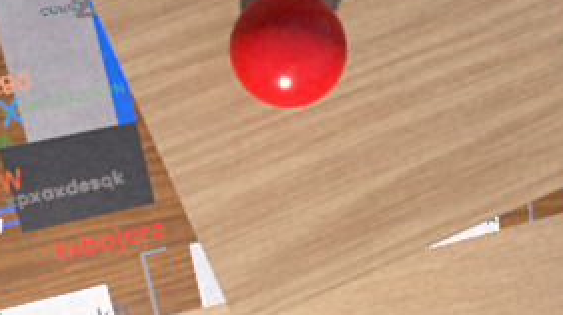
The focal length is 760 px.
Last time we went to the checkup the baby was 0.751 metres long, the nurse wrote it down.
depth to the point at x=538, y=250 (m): 1.559
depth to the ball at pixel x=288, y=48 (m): 0.395
